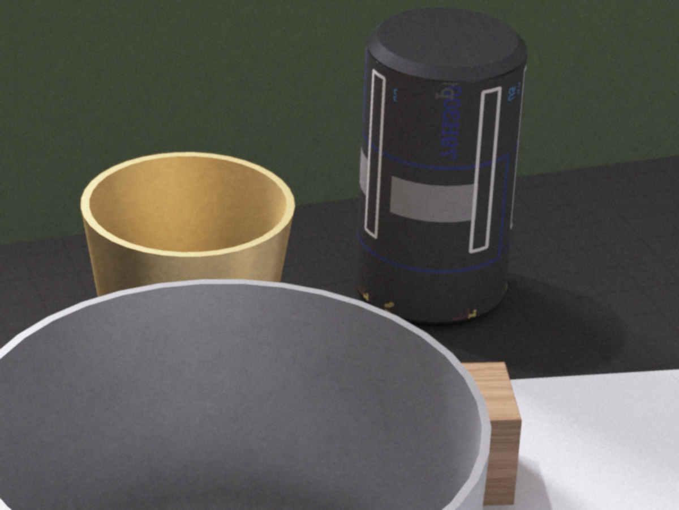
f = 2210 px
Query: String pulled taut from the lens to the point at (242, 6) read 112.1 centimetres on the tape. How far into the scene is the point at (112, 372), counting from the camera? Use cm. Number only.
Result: 70.6
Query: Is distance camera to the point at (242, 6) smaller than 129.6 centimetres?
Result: Yes.
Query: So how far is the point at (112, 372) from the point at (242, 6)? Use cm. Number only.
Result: 44.7
